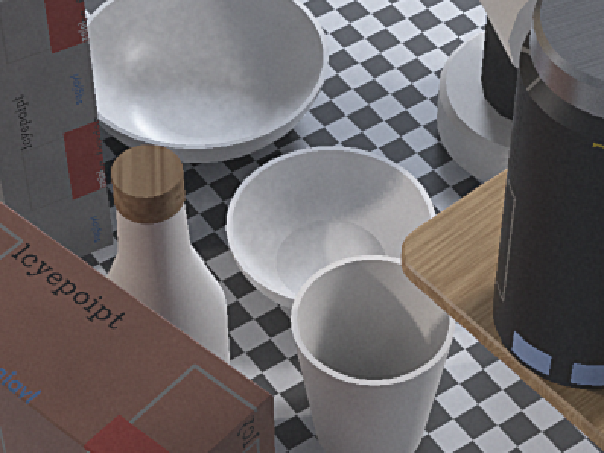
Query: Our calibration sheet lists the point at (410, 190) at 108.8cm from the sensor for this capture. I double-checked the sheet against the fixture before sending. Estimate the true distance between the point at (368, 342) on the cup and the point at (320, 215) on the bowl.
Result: I get 12.3cm.
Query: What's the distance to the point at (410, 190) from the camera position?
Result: It's 108.8cm away.
